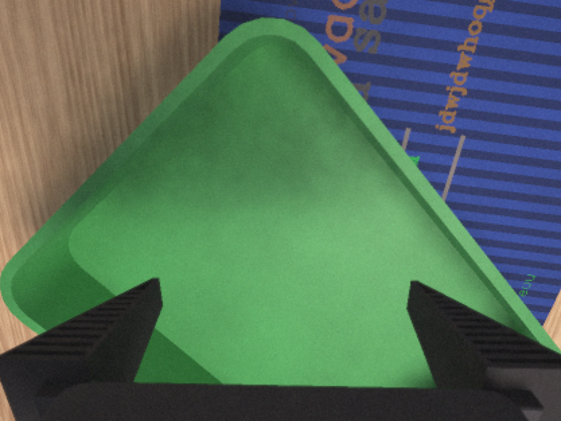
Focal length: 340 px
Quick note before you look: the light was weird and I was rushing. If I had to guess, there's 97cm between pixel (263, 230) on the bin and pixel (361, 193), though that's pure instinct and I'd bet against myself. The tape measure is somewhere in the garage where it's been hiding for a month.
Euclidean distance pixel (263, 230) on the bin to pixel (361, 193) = 7cm
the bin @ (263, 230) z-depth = 22cm
